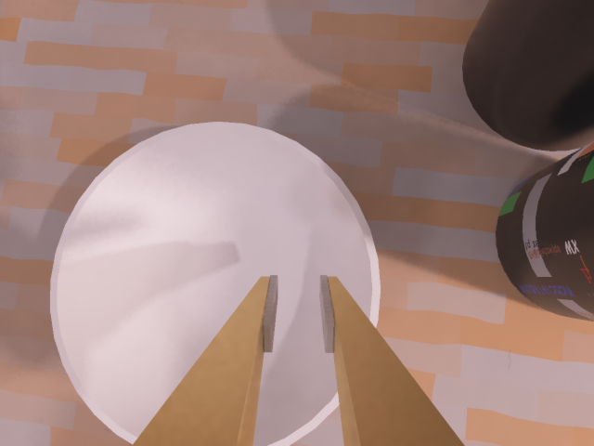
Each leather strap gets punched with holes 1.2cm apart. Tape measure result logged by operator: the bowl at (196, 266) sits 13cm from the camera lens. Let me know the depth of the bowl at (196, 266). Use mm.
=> The camera is separated from the bowl at (196, 266) by 130 mm.
